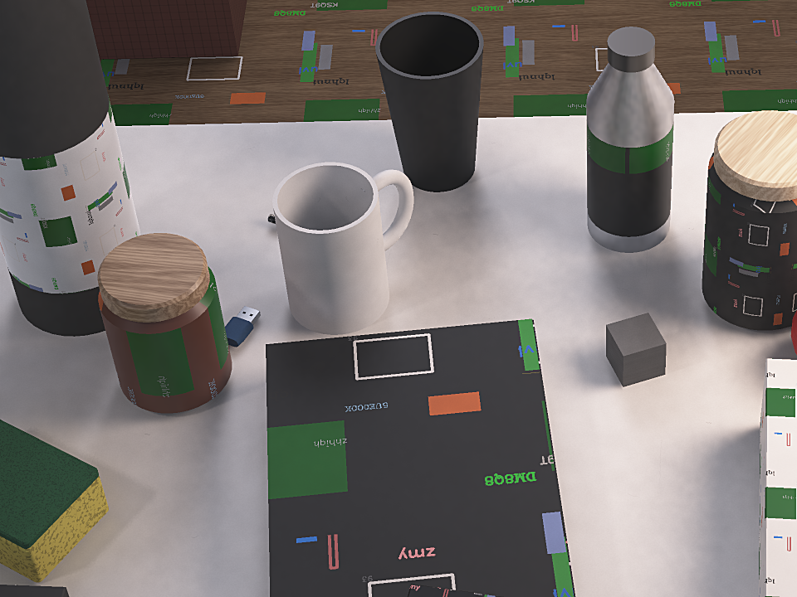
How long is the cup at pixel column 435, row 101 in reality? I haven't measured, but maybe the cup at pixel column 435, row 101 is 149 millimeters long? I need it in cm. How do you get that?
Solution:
Depth ≈ 133.9 cm
Edges: (419, 188), (431, 12)
Apparent span = √((431 - 419)² + (188 - 12)²) = 176 px
Focal length ≈ 1940 px
True span = depth × apparent span / focal length = 133.9 × 176 / 1940 = 12.1 cm
